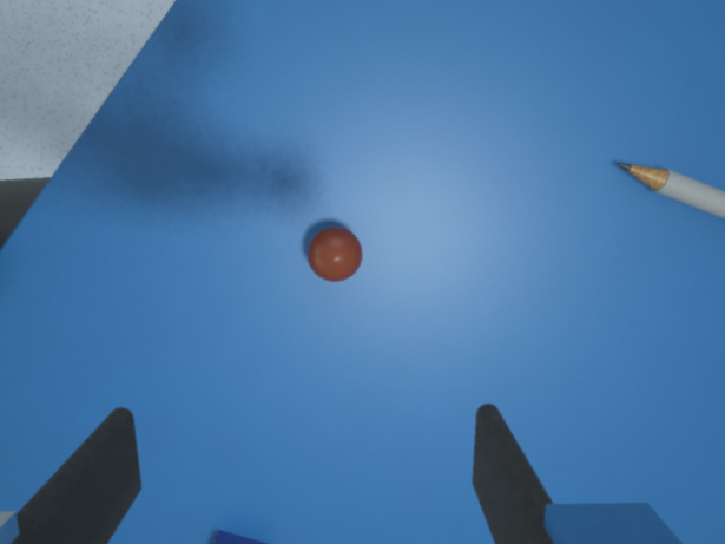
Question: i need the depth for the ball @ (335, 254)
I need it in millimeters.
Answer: 329 mm or so.

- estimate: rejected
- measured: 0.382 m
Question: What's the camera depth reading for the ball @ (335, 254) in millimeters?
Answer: The camera is 382 mm from the ball @ (335, 254).

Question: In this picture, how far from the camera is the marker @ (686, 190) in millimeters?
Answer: 414 mm.

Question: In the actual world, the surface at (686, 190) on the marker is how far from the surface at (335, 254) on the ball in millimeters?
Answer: 302 mm

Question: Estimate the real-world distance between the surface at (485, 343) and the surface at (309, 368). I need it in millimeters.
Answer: It comes to 165 mm.

